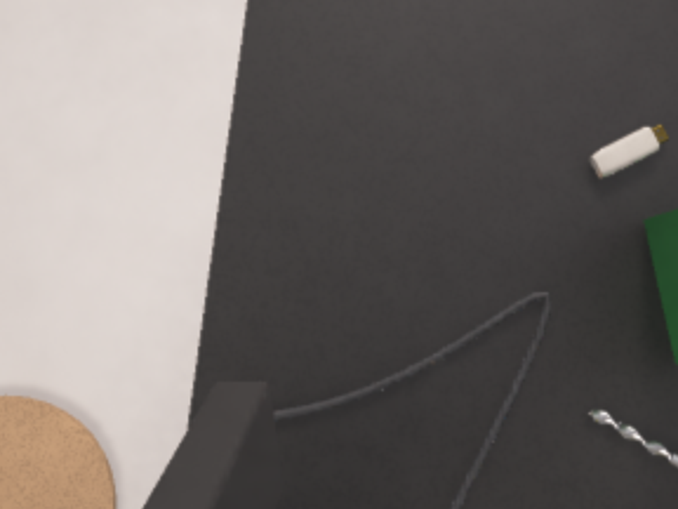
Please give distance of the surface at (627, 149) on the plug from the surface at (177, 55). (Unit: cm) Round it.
21 centimetres
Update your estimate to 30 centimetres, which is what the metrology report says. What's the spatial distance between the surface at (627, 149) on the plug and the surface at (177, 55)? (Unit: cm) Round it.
30 centimetres
